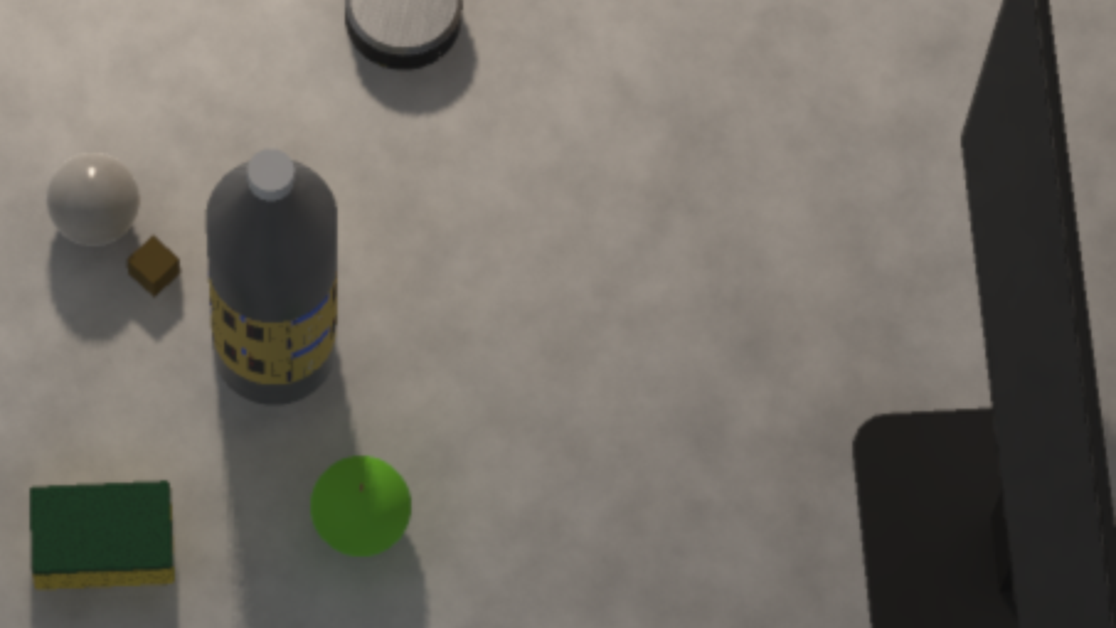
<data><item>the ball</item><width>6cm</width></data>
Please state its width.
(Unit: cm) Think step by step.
True size ~ 6.0 cm (from the question)
No estimate is needed, so the answer is 6.0 cm.
